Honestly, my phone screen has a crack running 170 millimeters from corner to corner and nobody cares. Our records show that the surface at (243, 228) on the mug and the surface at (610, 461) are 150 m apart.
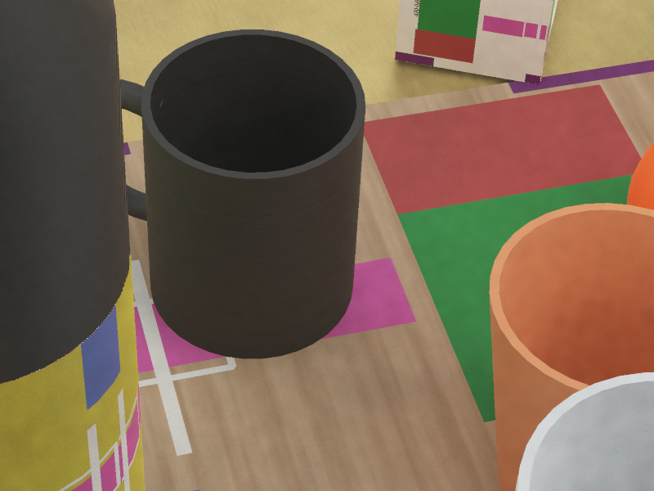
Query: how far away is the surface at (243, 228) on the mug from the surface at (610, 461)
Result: About 149 millimeters, going by the photo. Is 150 m a typo?
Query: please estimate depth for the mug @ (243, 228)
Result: 595 millimeters
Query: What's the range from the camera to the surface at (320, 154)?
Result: 656 millimeters
